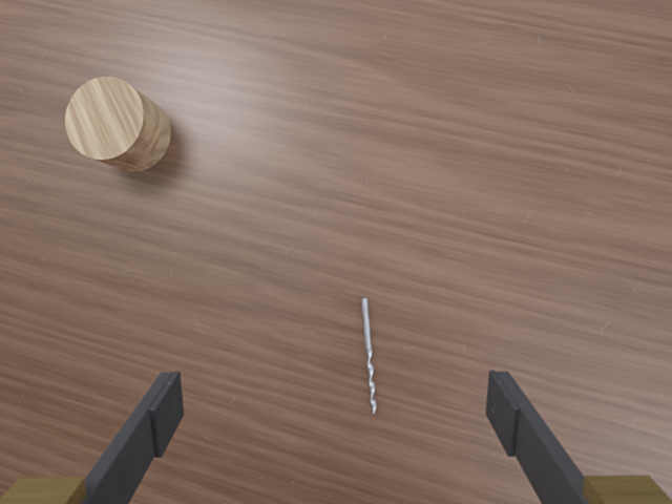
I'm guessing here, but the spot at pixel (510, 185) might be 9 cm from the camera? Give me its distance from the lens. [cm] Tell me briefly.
It's 25.8 cm away.

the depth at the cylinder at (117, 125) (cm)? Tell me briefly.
It's roughly 25.7 cm from the lens.

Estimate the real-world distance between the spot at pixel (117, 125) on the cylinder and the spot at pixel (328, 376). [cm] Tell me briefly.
It's about 17.8 cm.

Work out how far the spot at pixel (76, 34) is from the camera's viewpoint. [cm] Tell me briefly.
It's roughly 29.7 cm from the lens.

